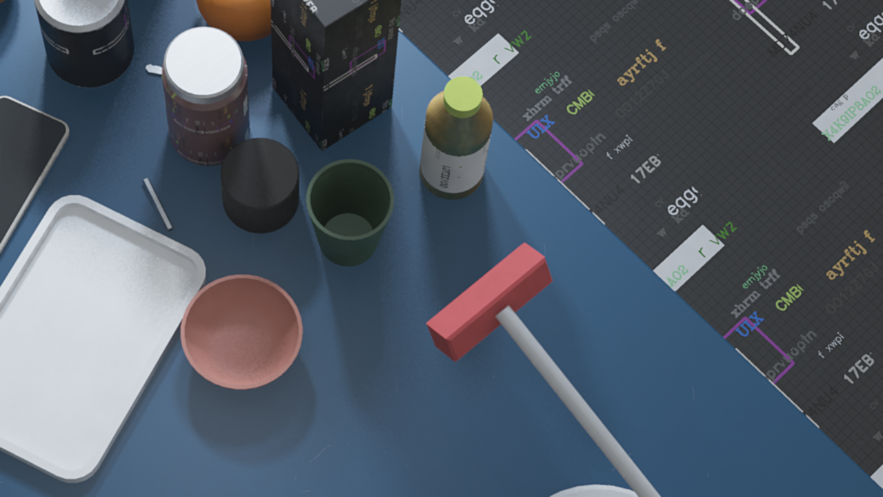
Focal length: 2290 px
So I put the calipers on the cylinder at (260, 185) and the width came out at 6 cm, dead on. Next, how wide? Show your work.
Real size: about 6.0 cm (your figure)
There's nothing to calculate: the width is 6.0 cm.
